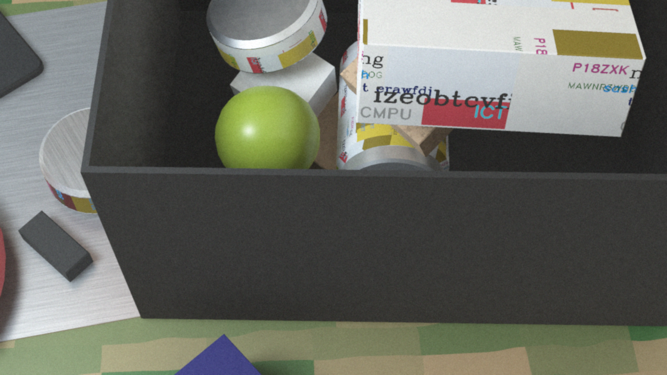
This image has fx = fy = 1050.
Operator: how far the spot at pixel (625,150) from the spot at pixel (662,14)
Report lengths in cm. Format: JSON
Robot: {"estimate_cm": 12.1}
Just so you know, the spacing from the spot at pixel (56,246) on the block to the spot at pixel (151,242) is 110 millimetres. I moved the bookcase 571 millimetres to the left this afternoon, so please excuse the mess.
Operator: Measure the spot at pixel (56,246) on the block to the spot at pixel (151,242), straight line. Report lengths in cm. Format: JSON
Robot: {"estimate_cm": 11}
